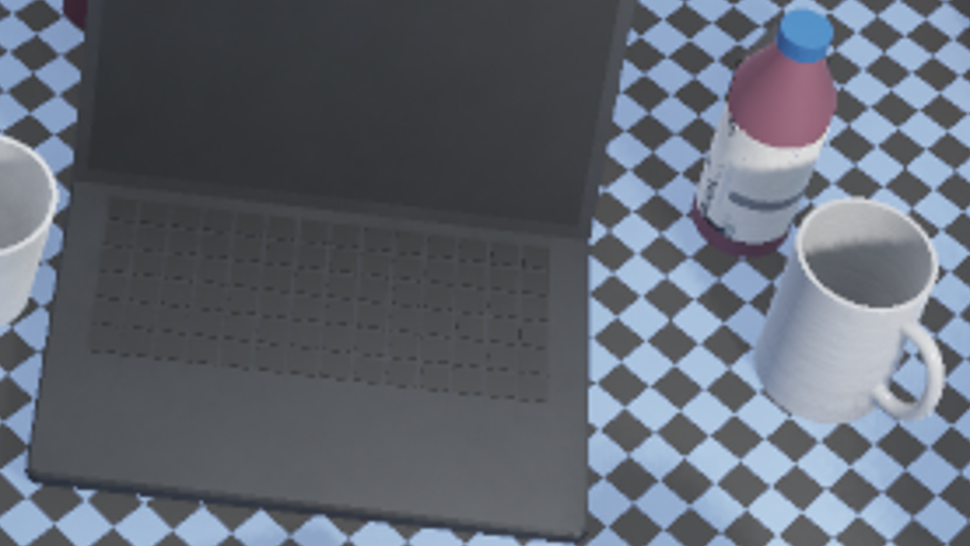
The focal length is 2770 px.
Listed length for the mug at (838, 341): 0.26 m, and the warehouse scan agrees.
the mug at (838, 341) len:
0.26 m.
